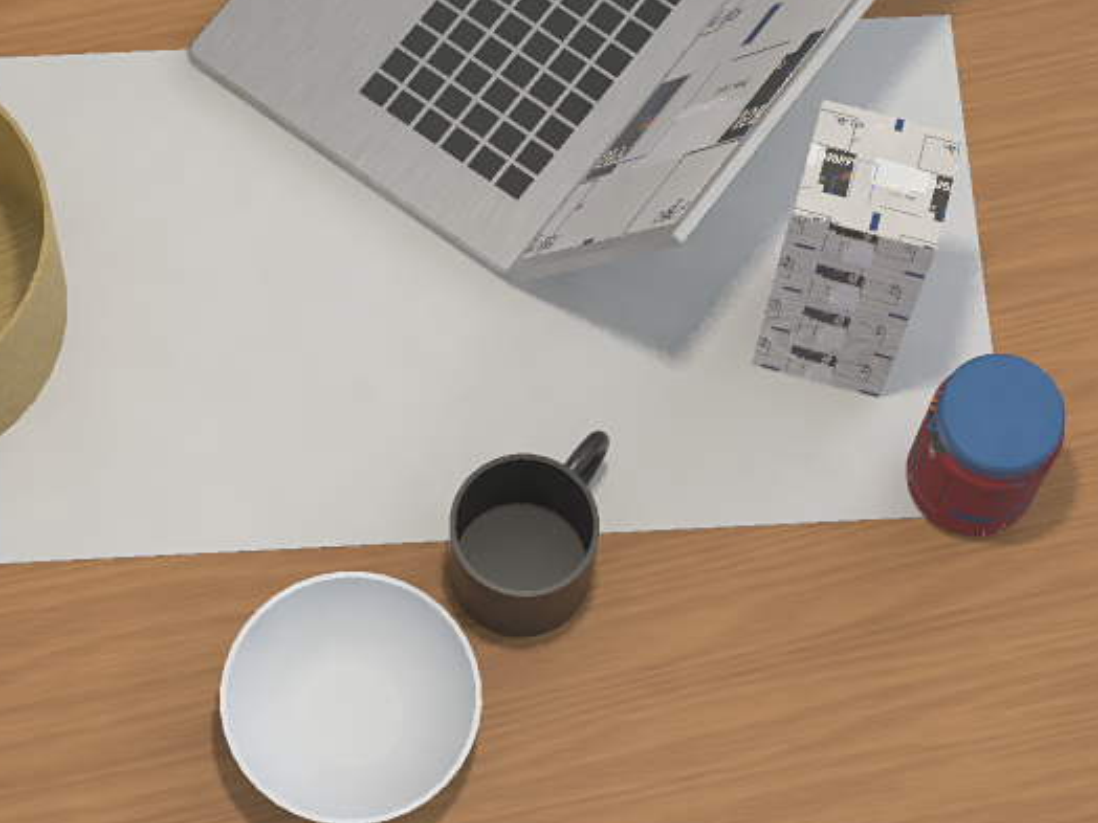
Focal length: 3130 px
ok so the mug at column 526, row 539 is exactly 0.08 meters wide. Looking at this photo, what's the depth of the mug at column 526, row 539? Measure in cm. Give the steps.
Physical size = 8.0 cm, as given
Edges: (451, 521), (597, 538)
Apparent size = sqrt((597 - 451)**2 + (538 - 521)**2) = 147 px
Distance = focal length * physical size / apparent size = 3130 * 8.0 / 147 = 170.3 cm
